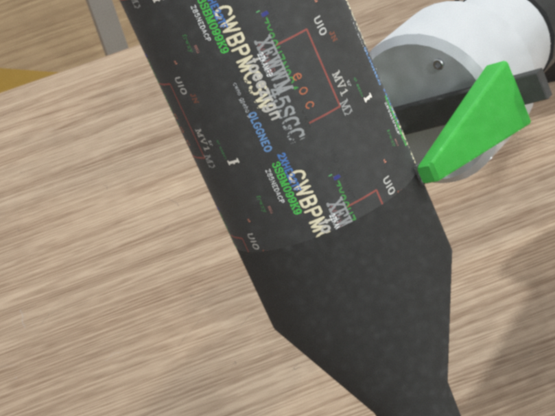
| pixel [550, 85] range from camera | 95.9 cm |
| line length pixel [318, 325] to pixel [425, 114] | 12.6 cm |
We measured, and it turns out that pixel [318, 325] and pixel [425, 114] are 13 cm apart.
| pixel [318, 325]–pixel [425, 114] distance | 13 cm |
